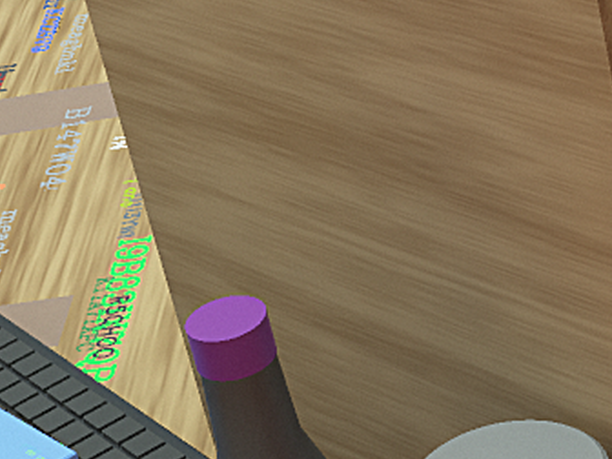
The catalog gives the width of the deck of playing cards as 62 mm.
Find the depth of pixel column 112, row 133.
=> ~1676 mm
